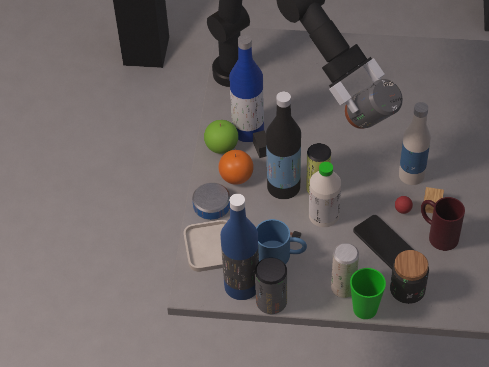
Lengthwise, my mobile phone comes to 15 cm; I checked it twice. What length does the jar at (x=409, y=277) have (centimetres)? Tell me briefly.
The overall length of the jar at (x=409, y=277) works out to 12 cm.
